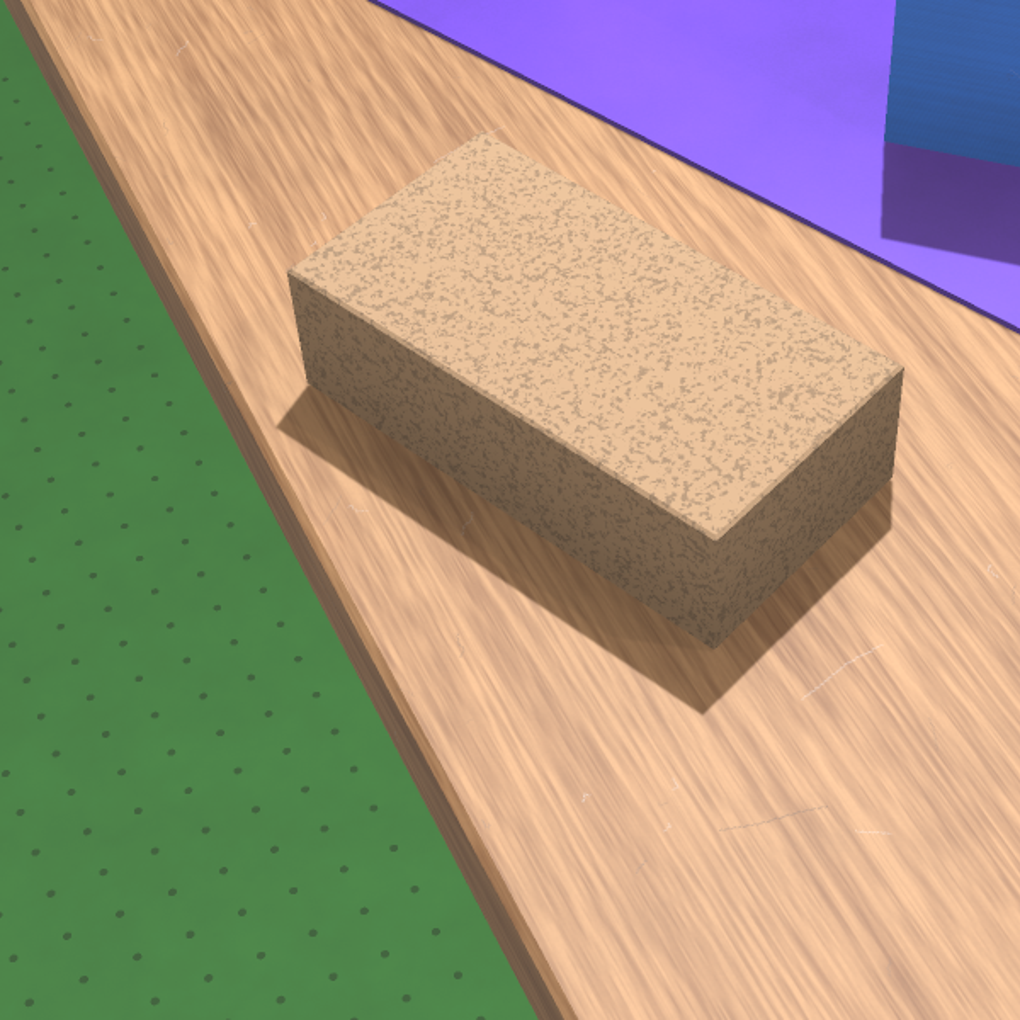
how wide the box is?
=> approximately 73 mm
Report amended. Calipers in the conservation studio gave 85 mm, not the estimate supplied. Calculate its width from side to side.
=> 85 mm
